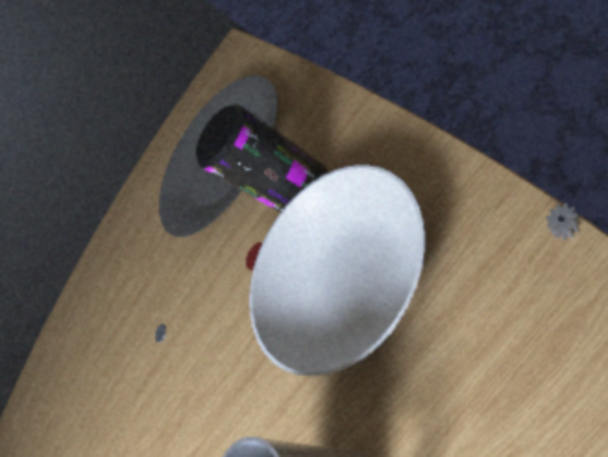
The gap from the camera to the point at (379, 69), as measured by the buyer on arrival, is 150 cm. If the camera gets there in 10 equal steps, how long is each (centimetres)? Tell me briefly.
That would be 15 cm.

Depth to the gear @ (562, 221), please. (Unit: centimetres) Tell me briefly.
The z-distance from the camera to the gear @ (562, 221) is 29.2 cm.

